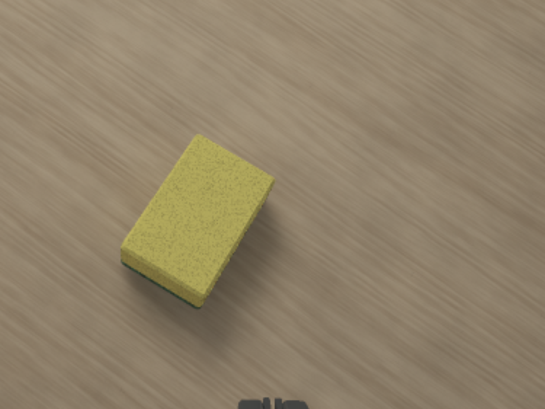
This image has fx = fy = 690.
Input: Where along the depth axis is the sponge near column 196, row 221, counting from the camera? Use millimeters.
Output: Roughly 407 millimeters.
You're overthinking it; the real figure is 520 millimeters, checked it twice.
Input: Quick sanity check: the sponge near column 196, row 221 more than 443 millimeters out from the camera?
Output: Yes.
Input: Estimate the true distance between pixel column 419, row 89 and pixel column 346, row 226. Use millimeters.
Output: Straight line: 159 millimeters.
